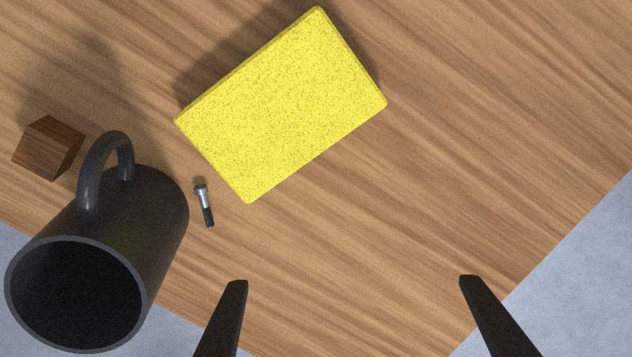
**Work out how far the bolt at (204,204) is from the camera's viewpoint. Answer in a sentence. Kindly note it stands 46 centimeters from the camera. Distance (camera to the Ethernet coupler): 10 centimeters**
The bolt at (204,204) sits 46 centimeters from the camera.

